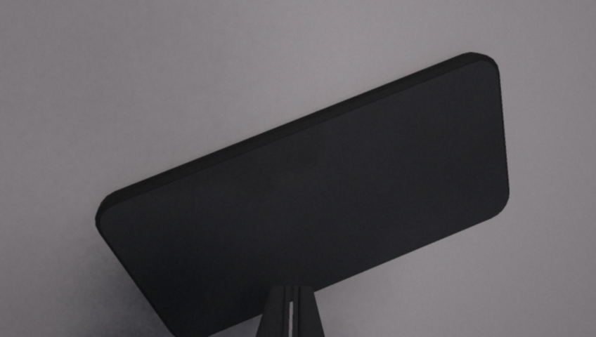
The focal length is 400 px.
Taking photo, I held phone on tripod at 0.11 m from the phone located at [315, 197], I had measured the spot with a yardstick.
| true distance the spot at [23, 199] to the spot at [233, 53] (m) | 0.064 |
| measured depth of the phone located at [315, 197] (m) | 0.11 |
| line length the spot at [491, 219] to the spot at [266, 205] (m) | 0.079 |
